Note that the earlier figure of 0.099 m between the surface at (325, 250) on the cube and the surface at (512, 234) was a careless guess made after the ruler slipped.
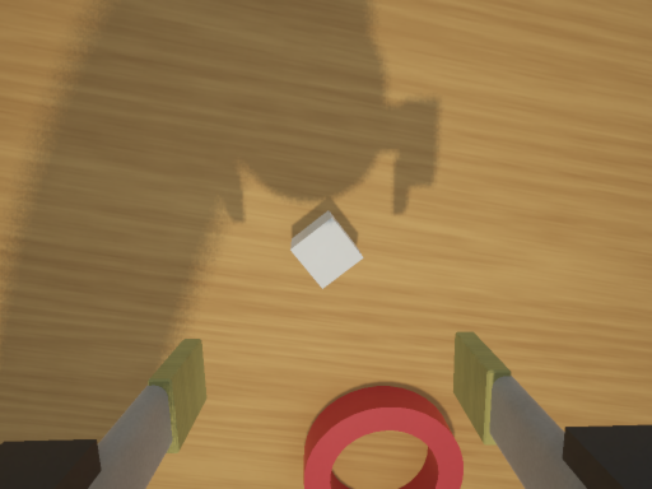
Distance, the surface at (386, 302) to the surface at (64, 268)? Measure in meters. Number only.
0.211
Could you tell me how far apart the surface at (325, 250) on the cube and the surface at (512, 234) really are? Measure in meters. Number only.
0.131
